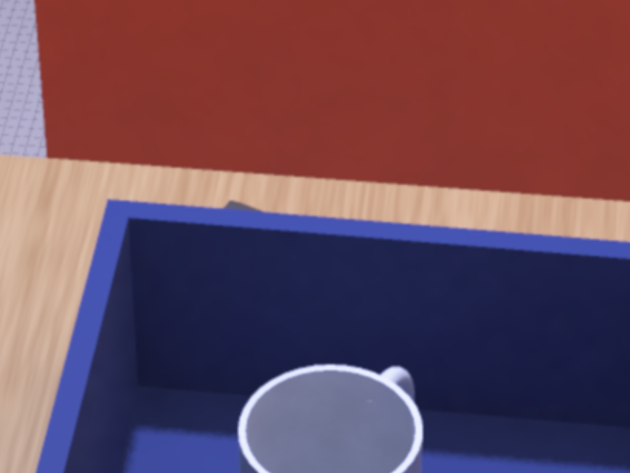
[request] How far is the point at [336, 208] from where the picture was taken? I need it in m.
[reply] 1.66 meters
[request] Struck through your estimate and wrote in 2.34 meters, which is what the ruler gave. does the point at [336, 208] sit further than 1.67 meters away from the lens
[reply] Yes
